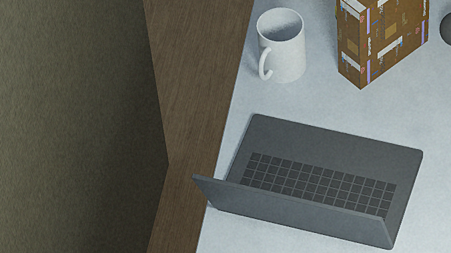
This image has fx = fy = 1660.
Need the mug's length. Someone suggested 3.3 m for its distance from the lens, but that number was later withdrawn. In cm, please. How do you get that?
Depth: about 303.2 cm
Edge pixels: (280, 7), (282, 82)
Size in pixels = sqrt((282 - 280)^2 + (82 - 7)^2) = 75 px
Real size = depth * size in pixels / focal length = 303.2 * 75 / 1660 = 13.7 cm
